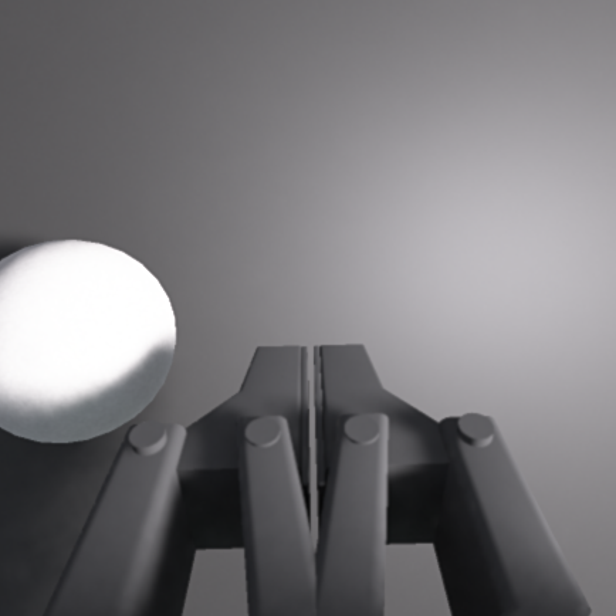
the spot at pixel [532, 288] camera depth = 16.2 cm.
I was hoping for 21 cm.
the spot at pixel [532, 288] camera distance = 16.2 cm.
